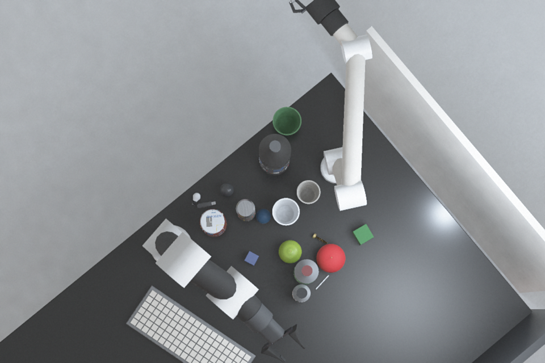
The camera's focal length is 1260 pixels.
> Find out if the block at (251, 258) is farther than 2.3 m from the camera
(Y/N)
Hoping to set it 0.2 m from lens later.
Y
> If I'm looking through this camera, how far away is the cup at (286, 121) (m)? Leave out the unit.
3.7
